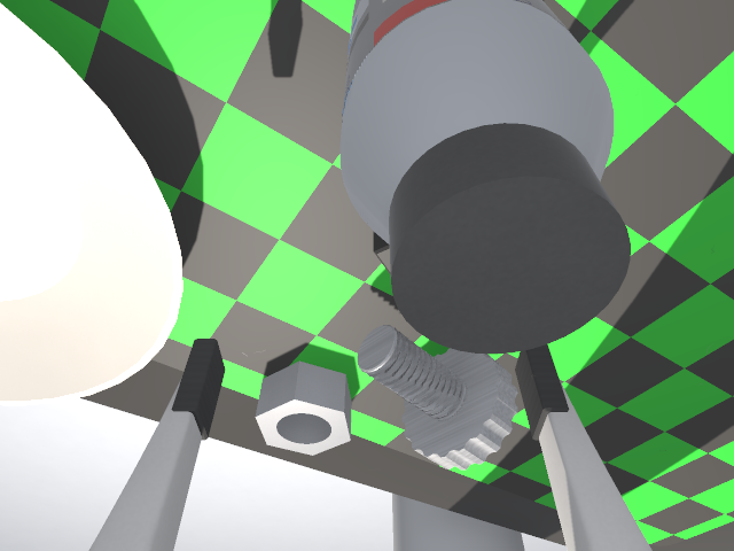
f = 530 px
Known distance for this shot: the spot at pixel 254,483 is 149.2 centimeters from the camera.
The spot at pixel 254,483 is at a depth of 149.2 centimeters.
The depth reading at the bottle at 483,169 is 5 centimeters.
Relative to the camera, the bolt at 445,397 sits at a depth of 16.4 centimeters.
